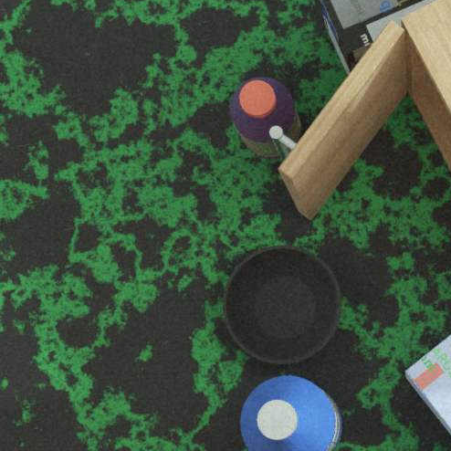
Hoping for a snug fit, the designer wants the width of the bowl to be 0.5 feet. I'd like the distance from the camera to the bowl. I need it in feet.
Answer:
6
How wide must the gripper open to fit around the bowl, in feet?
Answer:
0.3
